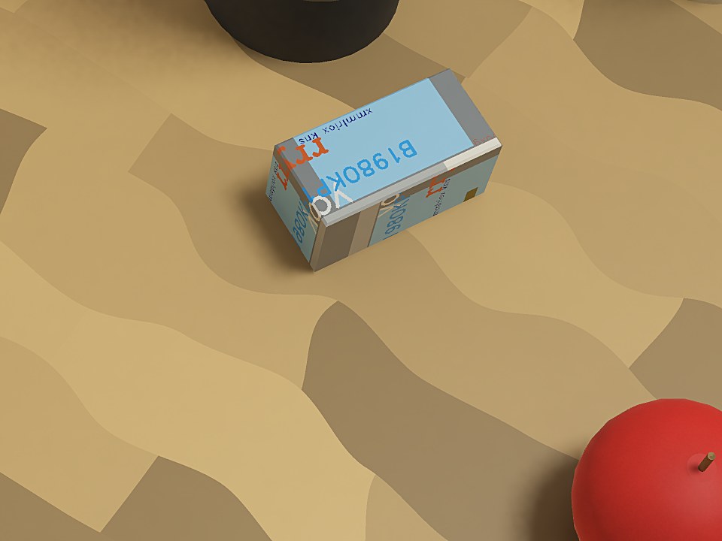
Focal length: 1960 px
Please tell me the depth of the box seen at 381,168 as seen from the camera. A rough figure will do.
Around 66 cm
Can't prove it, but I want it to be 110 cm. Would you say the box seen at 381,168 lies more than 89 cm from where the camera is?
No
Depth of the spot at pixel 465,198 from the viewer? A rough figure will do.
Around 70 cm
